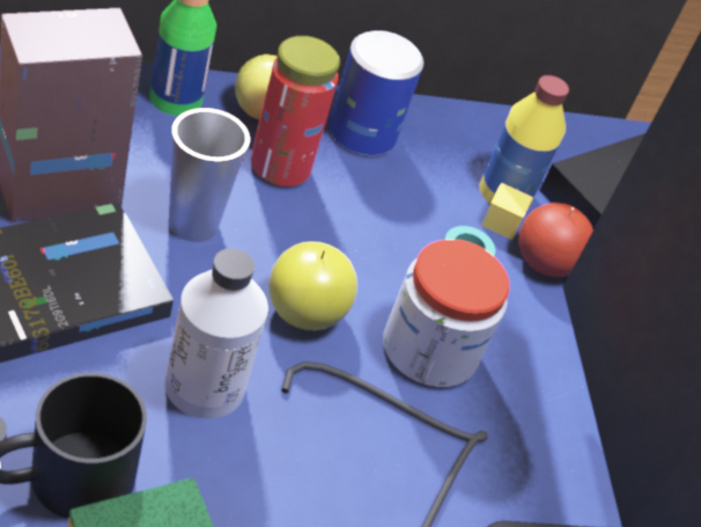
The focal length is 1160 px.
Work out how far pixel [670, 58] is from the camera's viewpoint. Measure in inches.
~123.3 in

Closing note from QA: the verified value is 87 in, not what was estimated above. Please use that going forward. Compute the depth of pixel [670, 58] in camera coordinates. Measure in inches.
87 in

